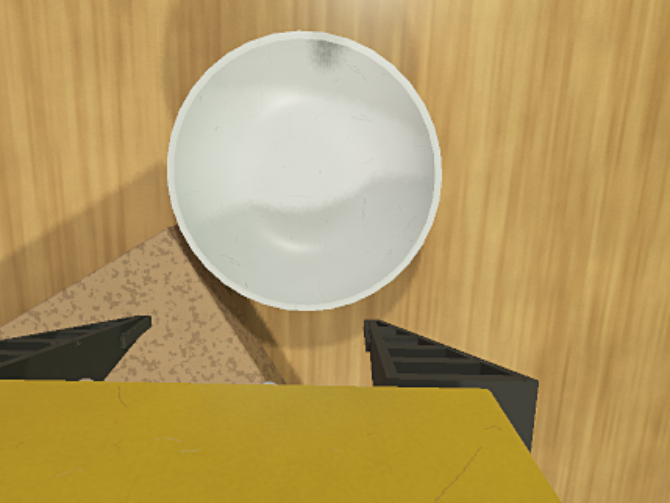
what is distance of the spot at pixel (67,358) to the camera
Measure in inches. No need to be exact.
approximately 4 inches

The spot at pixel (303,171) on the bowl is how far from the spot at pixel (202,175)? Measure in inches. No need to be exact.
approximately 2 inches

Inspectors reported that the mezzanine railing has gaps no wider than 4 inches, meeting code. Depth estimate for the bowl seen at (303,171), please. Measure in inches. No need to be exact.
approximately 9 inches

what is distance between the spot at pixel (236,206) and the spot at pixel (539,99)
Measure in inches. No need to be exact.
approximately 6 inches

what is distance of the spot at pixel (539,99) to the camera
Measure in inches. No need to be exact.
approximately 9 inches

